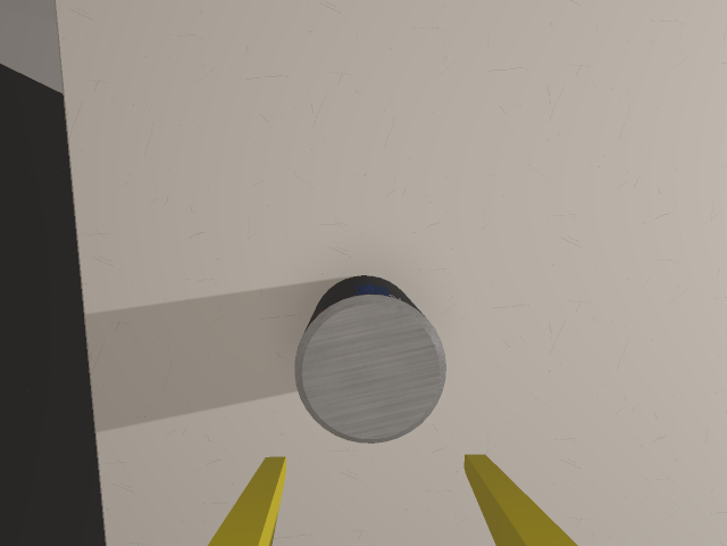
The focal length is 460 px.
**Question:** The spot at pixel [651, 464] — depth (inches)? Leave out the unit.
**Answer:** 13.5

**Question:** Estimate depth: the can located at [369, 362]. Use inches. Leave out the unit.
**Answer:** 8.6

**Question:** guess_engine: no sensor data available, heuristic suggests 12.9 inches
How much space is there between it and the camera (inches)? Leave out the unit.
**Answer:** 8.6

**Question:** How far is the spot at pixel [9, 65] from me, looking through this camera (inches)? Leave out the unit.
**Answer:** 45.5

